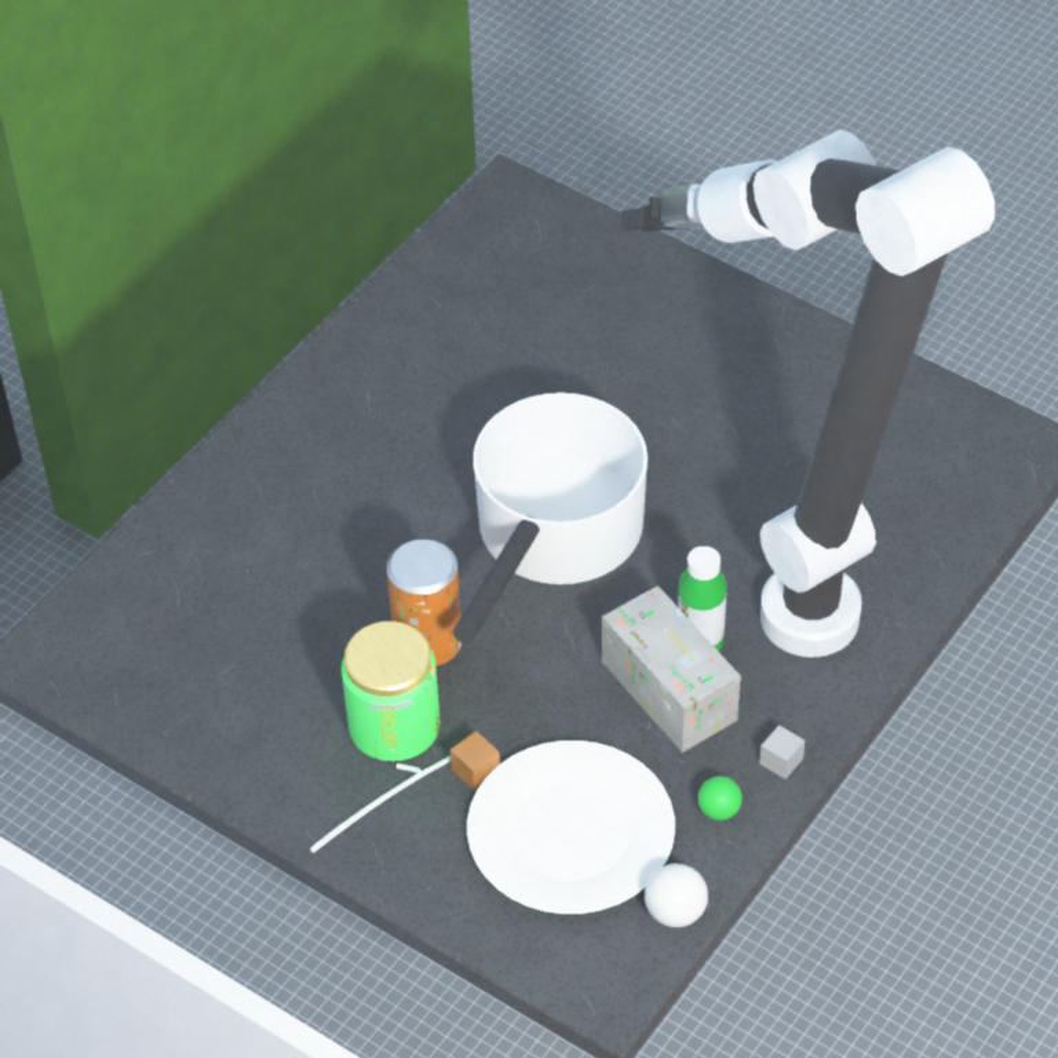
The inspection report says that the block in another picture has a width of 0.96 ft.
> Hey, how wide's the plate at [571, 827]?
~0.6 ft
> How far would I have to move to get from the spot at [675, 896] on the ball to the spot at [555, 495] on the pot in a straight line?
~1.7 ft
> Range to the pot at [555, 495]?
~9.2 ft
